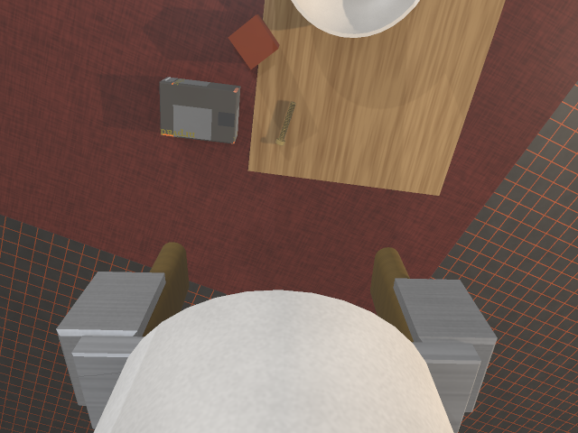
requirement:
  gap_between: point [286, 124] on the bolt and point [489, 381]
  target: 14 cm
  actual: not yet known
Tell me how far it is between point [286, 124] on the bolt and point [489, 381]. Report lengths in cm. 179.3
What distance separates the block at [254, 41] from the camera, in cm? 34.8
